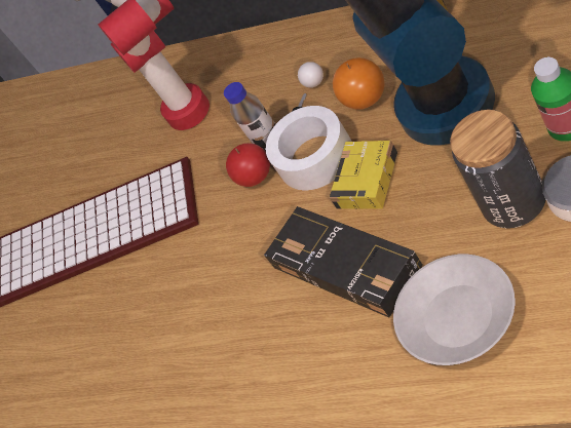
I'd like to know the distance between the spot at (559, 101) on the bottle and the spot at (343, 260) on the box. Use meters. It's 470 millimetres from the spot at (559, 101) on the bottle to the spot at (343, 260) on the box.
0.47 metres.

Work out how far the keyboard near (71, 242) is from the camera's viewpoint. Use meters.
2.49 metres.

